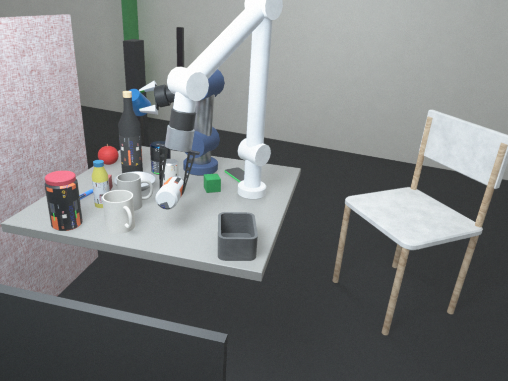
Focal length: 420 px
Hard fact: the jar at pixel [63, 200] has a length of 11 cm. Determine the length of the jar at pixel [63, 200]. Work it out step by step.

True size ≈ 11.0 cm (given)
No estimate is needed, so the answer is 11.0 cm.
